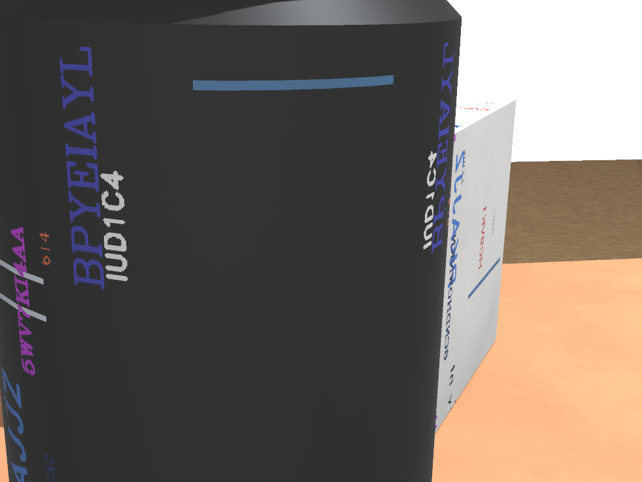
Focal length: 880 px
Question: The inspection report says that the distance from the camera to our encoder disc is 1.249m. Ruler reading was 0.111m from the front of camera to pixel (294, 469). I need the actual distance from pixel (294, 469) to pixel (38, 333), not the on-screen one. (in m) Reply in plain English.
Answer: I get 0.037m.

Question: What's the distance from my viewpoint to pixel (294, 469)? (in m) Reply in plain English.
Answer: The stated value is 0.111m.

